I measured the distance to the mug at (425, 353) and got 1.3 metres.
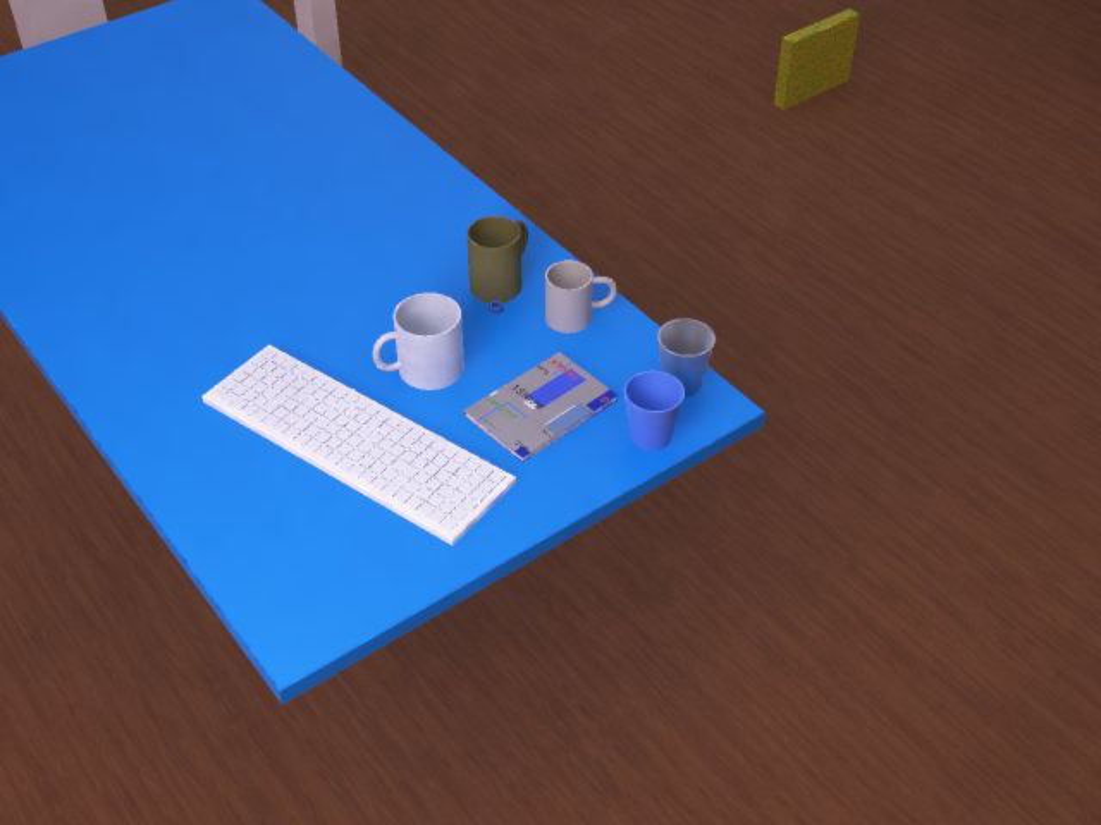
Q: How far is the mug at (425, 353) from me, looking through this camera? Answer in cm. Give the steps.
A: Depth = 130.0 cm (given)
There's nothing to calculate: the depth is 130.0 cm.
